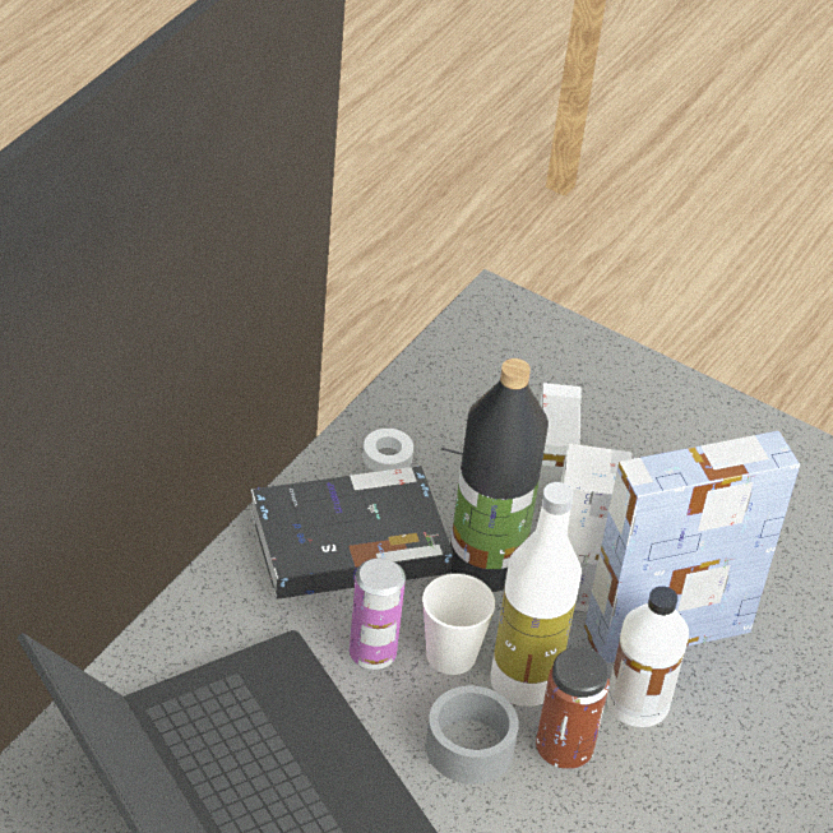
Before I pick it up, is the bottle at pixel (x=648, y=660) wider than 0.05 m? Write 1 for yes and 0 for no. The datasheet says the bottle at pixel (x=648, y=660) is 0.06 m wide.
1

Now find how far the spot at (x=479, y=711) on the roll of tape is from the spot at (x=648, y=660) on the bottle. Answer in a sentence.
I get 0.17 m.

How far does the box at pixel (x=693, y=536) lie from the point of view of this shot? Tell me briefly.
2.15 m from the camera.

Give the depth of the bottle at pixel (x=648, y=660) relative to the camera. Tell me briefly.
Depth: 2.13 m.

